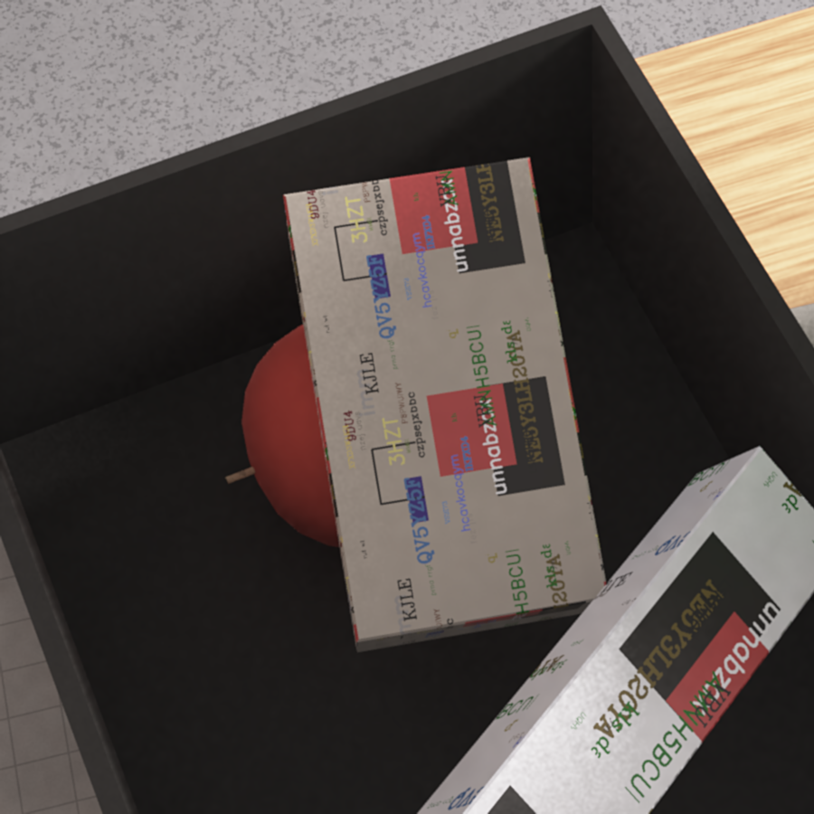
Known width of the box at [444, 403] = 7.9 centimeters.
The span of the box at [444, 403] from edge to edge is 7.9 centimeters.
